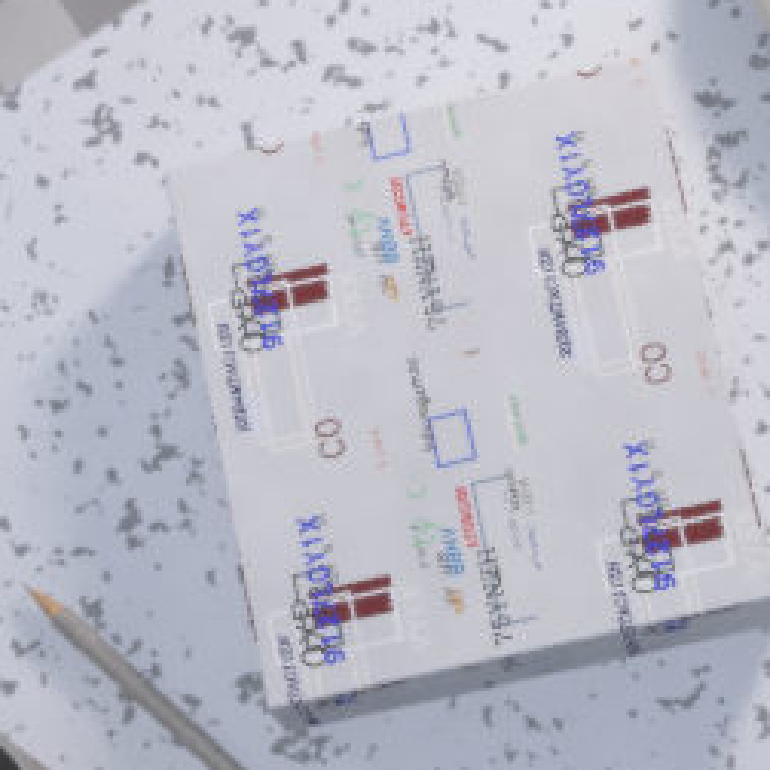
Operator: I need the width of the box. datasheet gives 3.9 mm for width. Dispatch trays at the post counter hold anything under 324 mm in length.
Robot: It looks closer to 154 mm, so I'd double-check that 3.9 mm.
